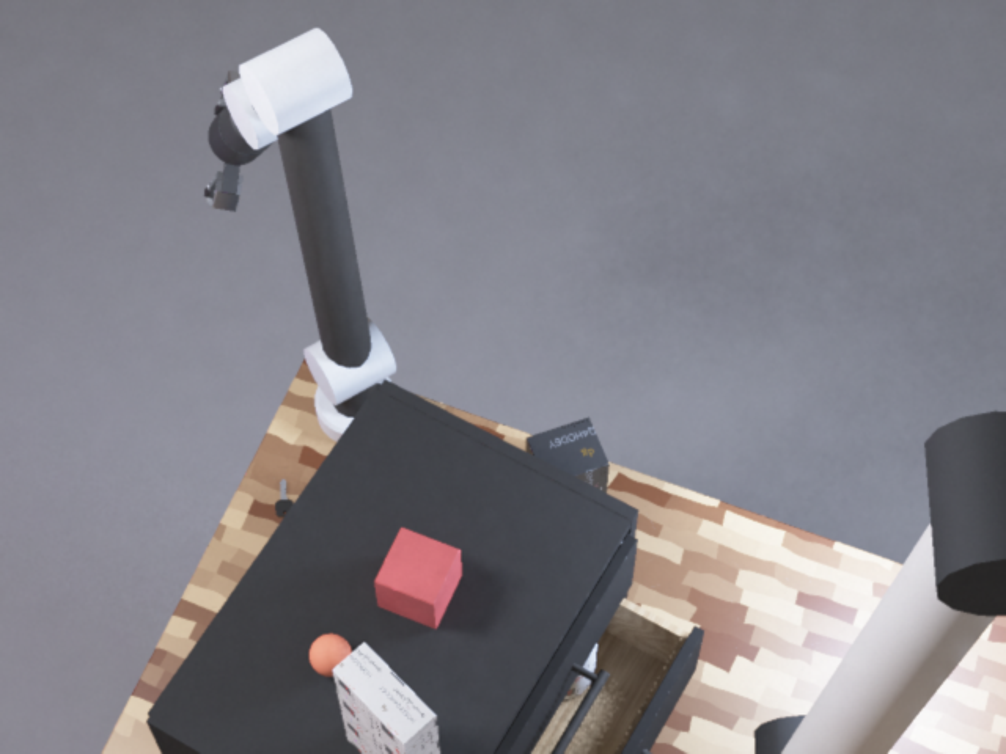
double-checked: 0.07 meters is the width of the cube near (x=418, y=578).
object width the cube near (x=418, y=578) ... 0.07 meters
